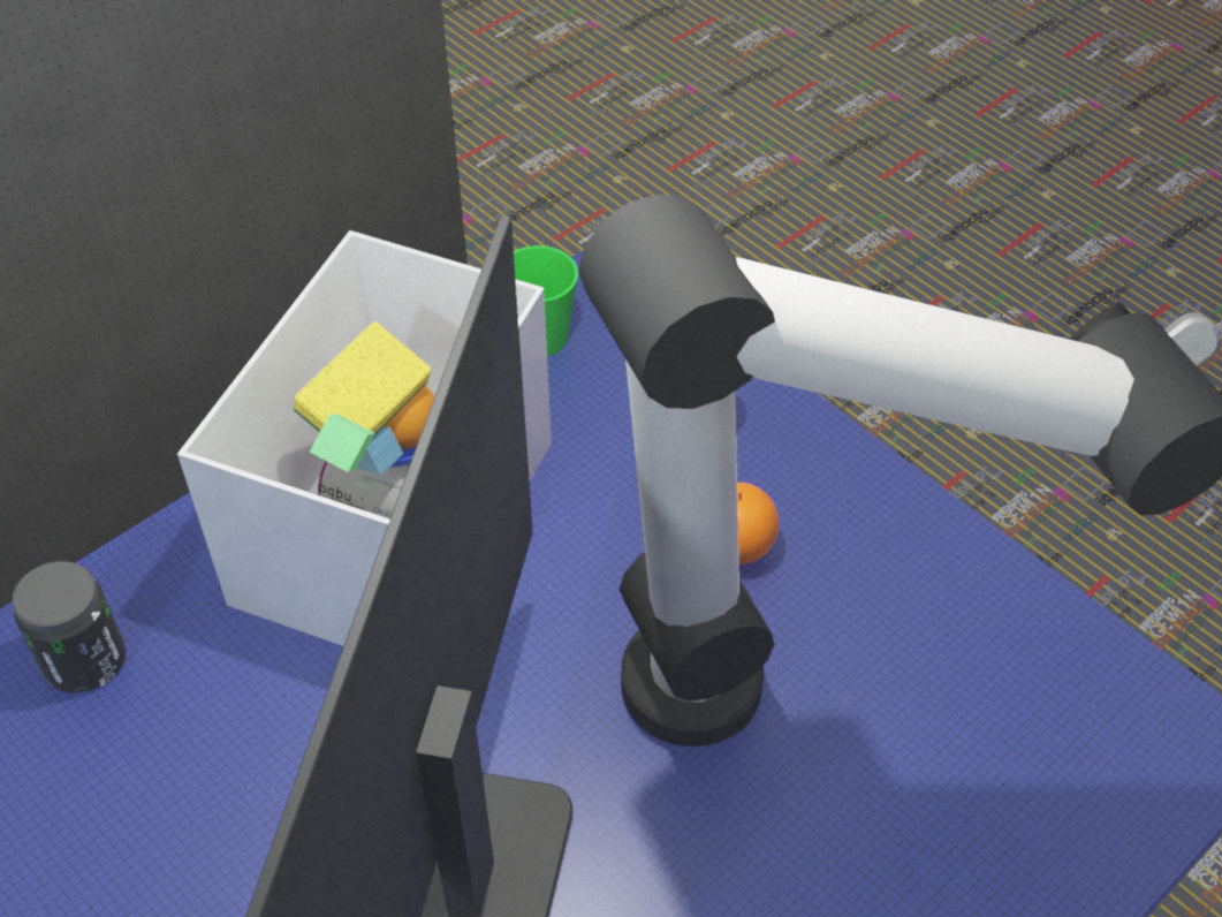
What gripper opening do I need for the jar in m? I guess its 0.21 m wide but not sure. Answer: 0.07 m
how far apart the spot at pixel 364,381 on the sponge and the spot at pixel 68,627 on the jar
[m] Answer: 0.33 m
